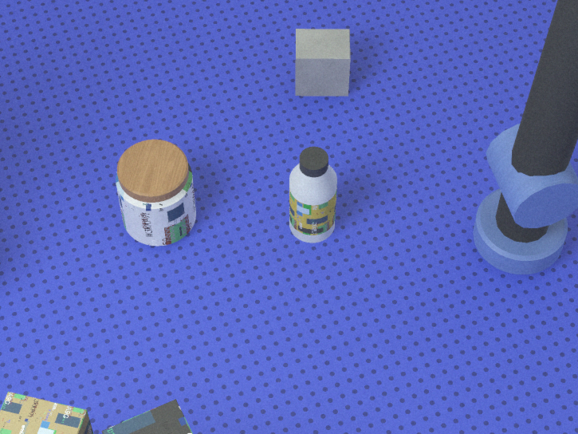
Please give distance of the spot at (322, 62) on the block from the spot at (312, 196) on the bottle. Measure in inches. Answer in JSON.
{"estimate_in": 8.1}
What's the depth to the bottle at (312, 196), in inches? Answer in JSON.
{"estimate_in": 53.5}
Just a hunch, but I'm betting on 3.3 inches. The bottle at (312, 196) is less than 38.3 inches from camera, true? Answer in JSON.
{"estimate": false}
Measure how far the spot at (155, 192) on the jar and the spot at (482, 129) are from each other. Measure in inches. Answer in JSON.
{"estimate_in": 15.9}
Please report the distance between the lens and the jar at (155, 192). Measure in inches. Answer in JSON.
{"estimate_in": 53.1}
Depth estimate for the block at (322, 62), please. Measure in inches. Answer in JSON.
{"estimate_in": 58.8}
